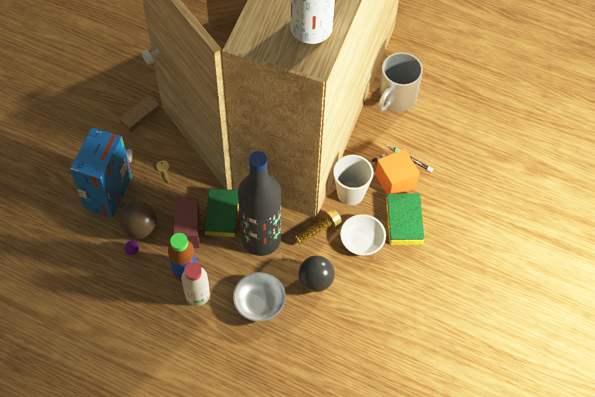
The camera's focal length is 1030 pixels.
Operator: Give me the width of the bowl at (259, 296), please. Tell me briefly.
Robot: The bowl at (259, 296): about 0.09m.
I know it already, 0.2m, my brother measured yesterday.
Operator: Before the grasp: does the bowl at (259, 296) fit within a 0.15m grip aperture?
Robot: Nope
